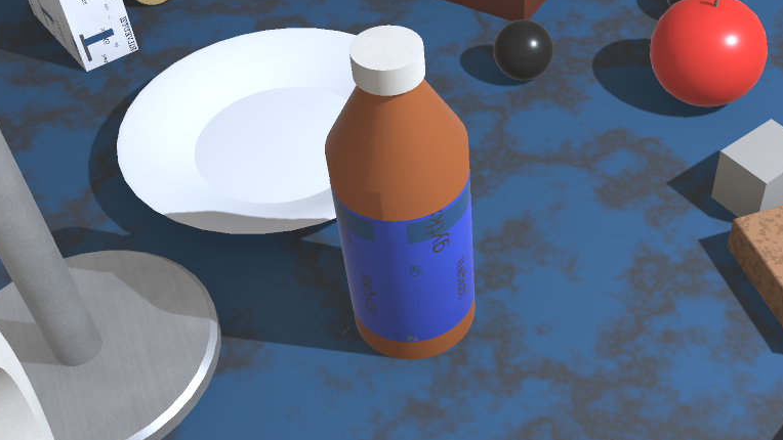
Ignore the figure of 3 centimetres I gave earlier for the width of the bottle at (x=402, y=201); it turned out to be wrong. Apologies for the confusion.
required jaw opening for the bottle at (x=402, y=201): 6 centimetres
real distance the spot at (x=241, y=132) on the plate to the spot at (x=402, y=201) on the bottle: 23 centimetres
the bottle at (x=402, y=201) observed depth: 41 centimetres
